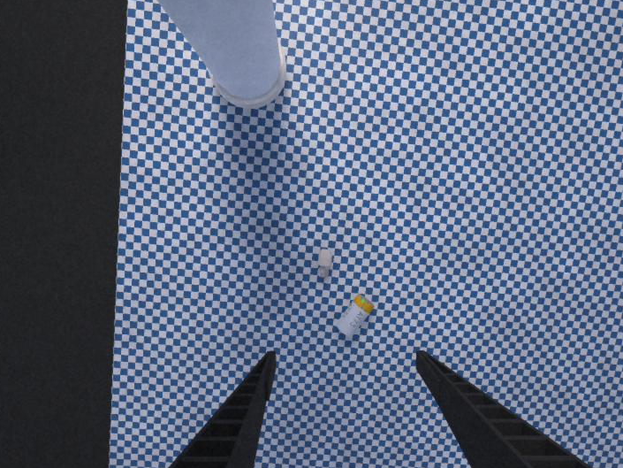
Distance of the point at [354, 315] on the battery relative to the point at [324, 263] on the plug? My estimate is 75 millimetres.
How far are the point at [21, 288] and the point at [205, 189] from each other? I'd say 1276 millimetres.
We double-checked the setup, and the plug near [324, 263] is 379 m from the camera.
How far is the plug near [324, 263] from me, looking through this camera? That 379 m doesn't fit this picture. I'd estimate 379 millimetres.
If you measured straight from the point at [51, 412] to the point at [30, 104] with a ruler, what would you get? Just about 1193 millimetres.
